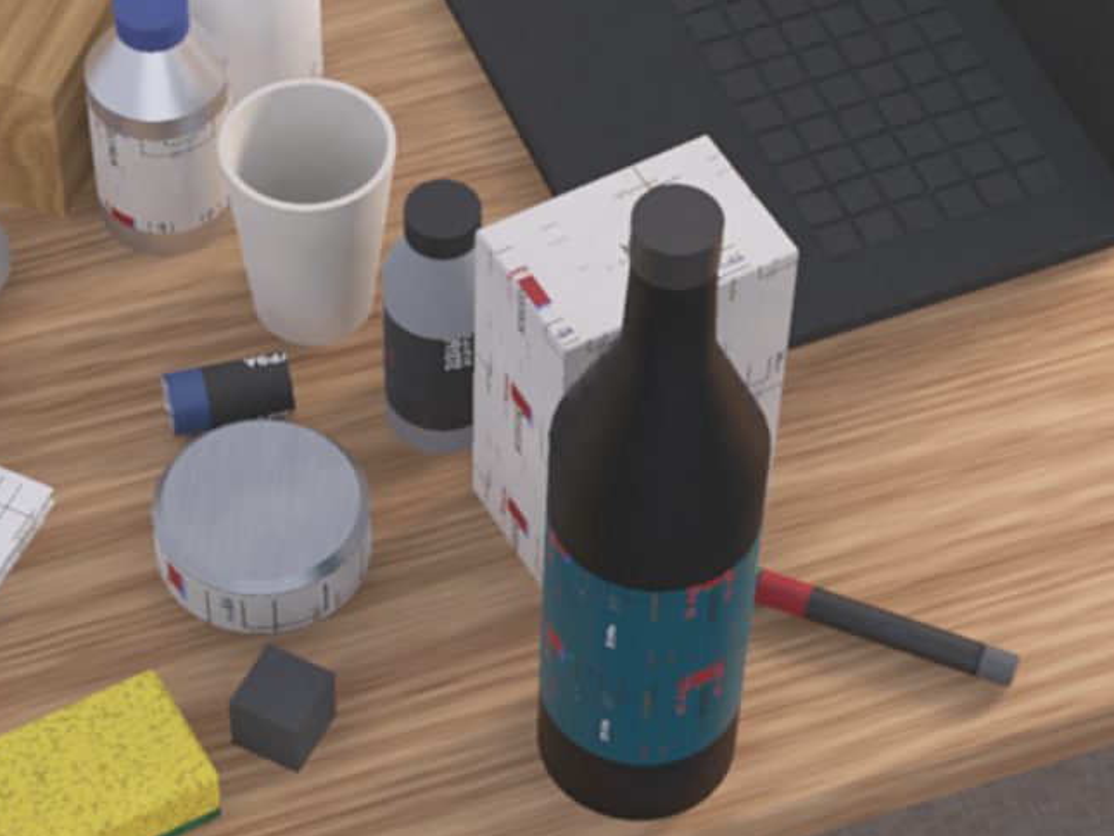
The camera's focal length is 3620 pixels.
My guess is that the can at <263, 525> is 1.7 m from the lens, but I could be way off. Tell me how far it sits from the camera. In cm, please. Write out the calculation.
Actual size ~ 8.3 cm
Endpoints: (154, 525), (370, 525)
Size in pixels = 370 - 154 = 216 px
Depth = focal length * actual size / size in pixels = 3620 * 8.3 / 216 = 139.1 cm
